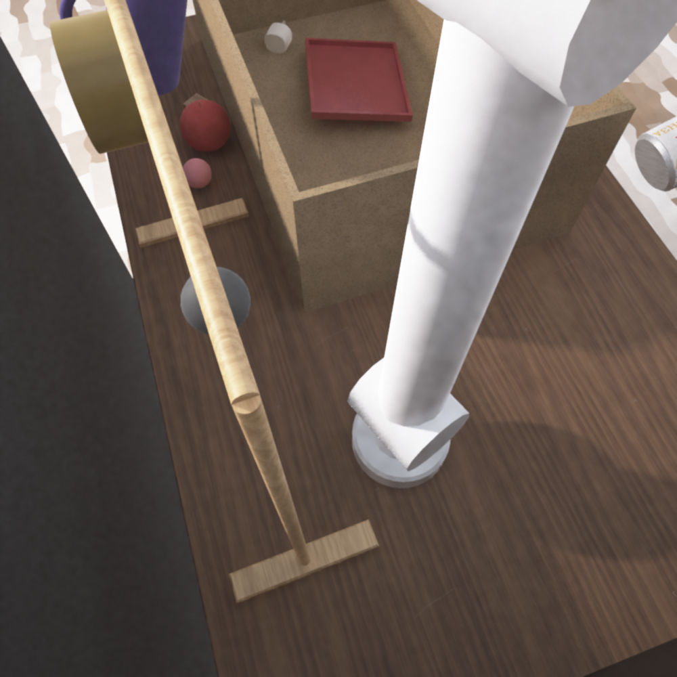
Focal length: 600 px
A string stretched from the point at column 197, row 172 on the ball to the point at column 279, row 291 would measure 22.2 cm.
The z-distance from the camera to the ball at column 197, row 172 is 86.9 cm.
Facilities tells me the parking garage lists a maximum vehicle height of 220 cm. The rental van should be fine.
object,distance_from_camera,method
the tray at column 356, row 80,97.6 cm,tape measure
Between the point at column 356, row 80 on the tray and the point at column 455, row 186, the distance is 76 cm.
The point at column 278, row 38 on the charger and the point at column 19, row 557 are 86.7 cm apart.
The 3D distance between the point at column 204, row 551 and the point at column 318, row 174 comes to 55.6 cm.
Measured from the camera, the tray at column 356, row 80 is 97.6 cm away.
